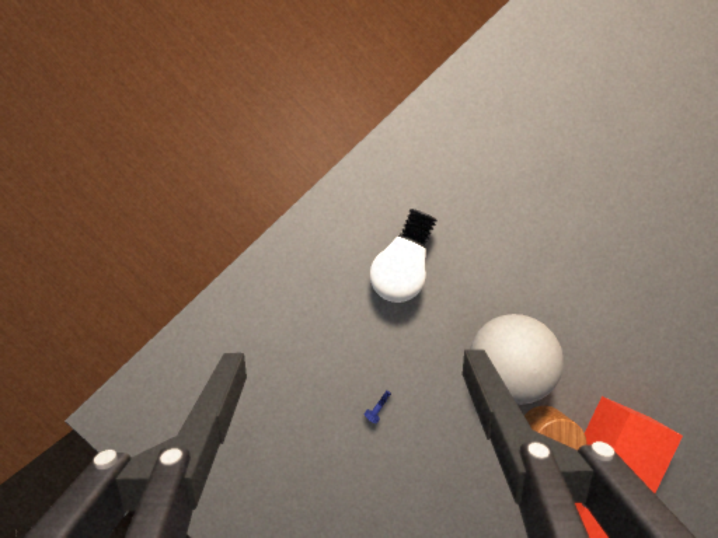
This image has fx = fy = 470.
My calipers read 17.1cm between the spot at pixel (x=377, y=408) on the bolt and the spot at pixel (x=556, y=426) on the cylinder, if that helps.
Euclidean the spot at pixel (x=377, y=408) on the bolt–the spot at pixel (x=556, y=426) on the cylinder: 17.1cm
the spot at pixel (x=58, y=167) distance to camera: 110.3cm
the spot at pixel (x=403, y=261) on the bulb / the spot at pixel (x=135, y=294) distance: 93.1cm
